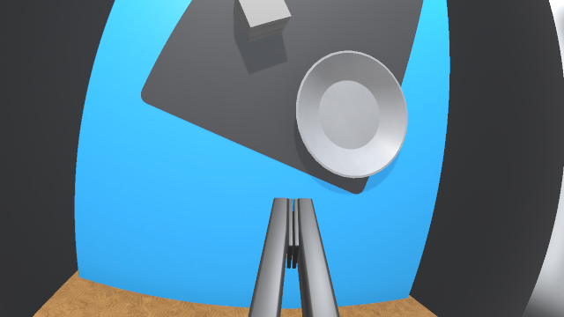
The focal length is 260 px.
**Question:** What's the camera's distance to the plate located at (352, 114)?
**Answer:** Roughly 13.5 inches.

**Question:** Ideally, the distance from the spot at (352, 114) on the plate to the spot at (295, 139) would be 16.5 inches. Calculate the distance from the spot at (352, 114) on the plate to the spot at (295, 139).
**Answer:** Roughly 3.5 inches.

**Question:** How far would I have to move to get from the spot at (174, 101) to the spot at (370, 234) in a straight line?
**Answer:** Roughly 13.2 inches.

